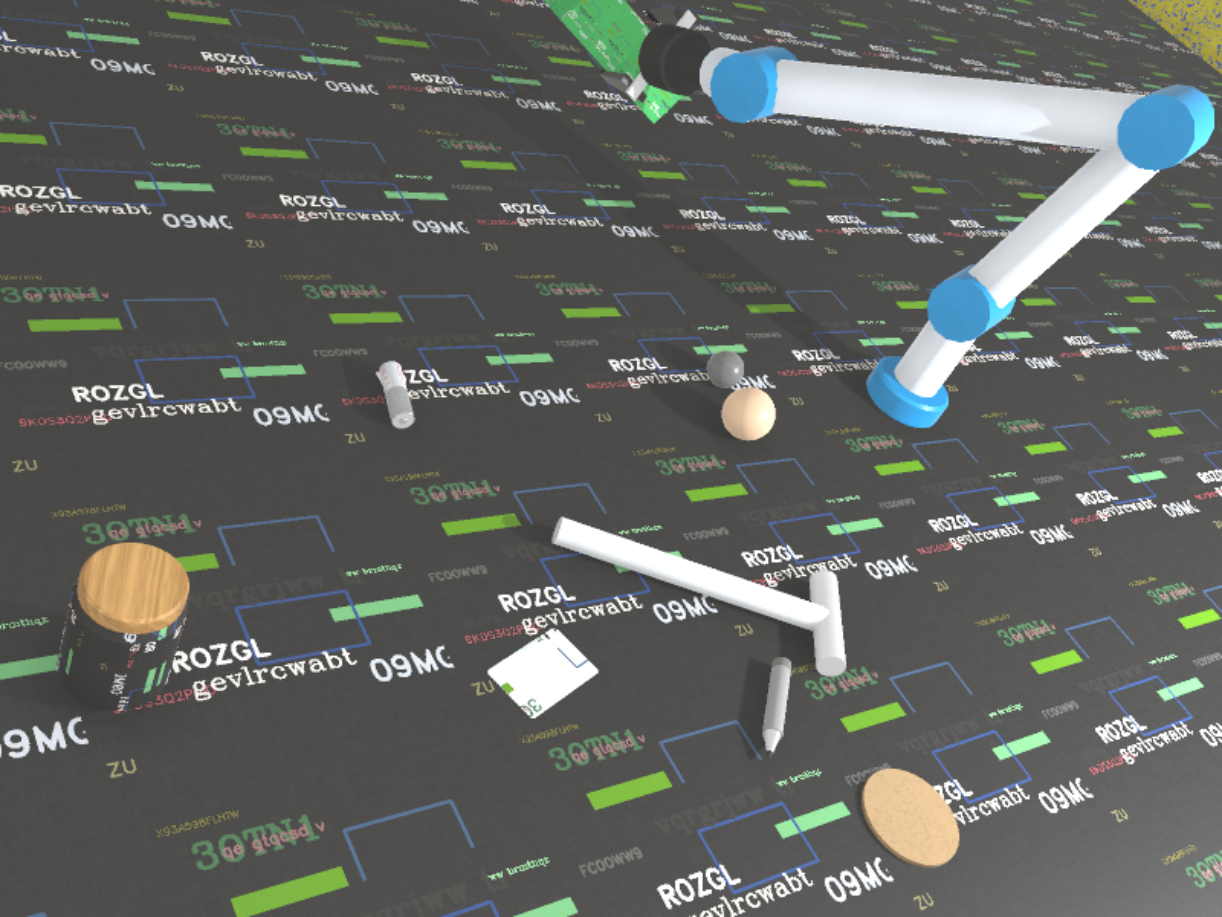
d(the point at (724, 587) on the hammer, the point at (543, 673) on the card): 21.2 centimetres
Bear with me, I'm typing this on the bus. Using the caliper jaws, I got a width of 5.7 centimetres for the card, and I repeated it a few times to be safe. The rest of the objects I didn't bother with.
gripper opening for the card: 5.7 centimetres
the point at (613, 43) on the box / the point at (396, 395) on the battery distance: 70.8 centimetres
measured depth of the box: 176.4 centimetres
